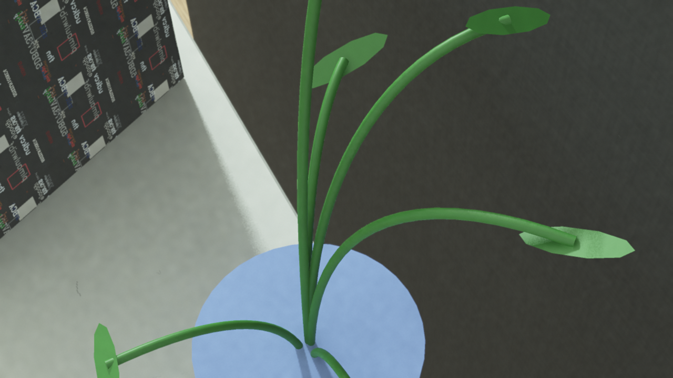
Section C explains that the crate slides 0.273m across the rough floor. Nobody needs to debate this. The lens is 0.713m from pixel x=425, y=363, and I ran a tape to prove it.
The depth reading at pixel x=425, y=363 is 0.713m.
